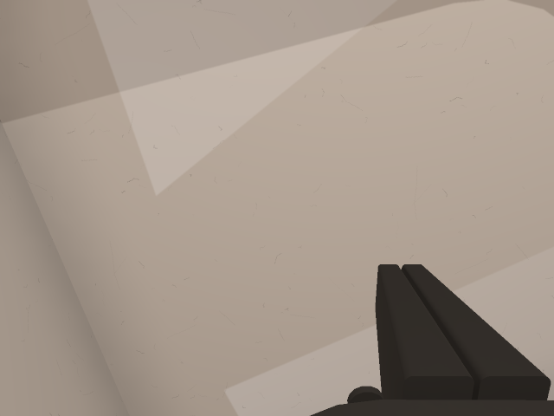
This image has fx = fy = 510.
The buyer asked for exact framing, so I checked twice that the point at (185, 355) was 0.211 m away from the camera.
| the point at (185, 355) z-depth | 0.211 m |
